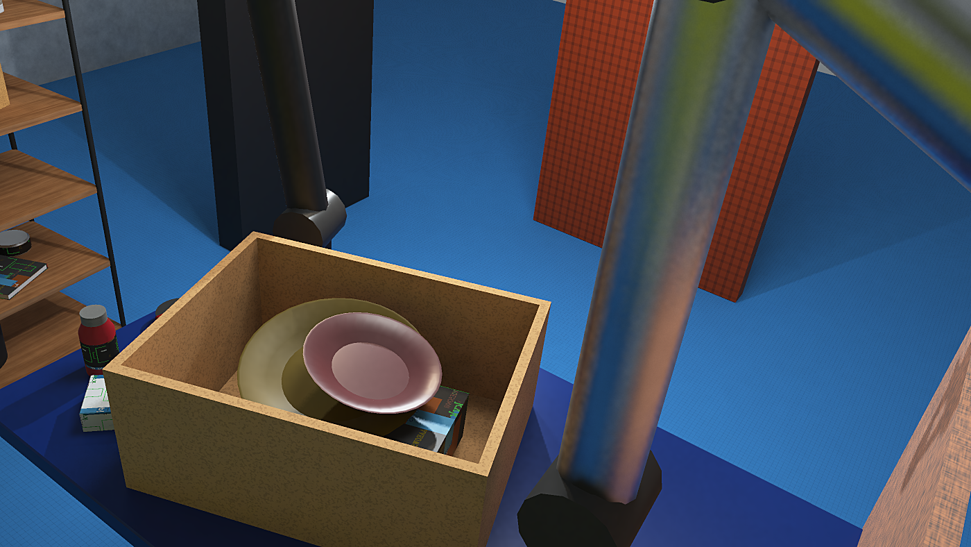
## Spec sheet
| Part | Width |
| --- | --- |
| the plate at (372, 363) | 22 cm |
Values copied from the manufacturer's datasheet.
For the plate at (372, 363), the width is 22 cm.
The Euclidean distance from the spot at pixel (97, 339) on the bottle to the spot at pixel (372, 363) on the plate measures 51.1 cm.
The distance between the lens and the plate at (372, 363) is 127 cm.
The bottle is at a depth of 139 cm.
